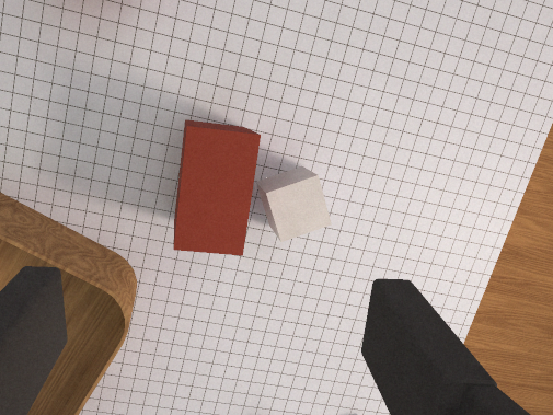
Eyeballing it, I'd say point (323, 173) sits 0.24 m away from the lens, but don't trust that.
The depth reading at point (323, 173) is 0.307 m.
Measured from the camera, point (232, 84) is 0.275 m away.
